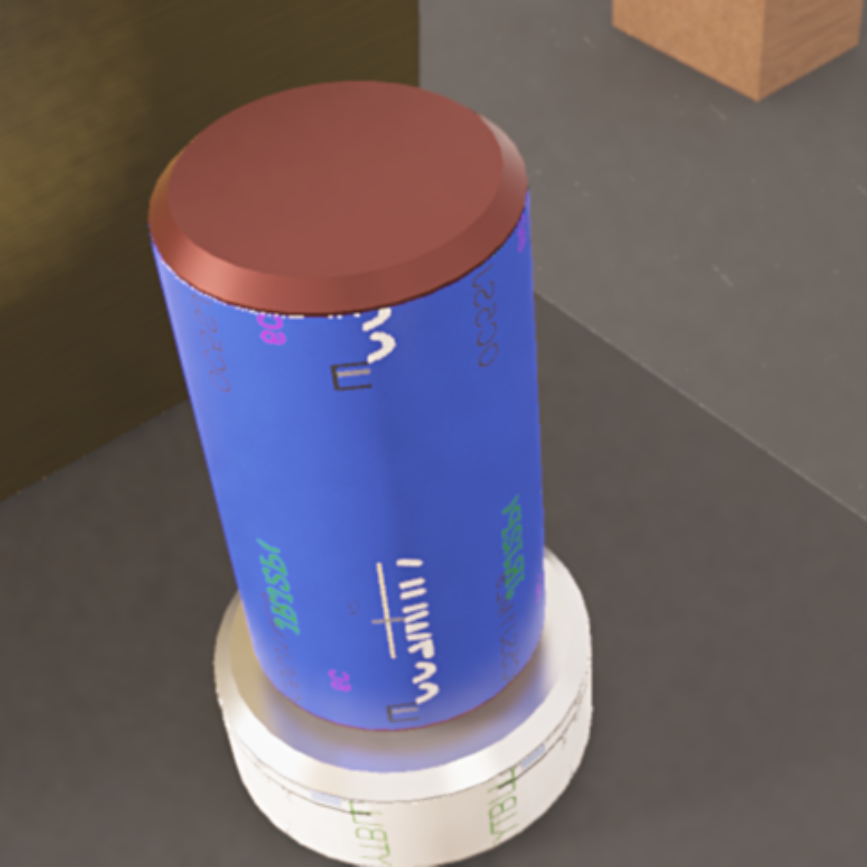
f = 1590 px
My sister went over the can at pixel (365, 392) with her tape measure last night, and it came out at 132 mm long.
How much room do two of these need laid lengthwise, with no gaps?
That comes to 264 mm.
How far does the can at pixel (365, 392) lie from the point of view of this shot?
266 mm.
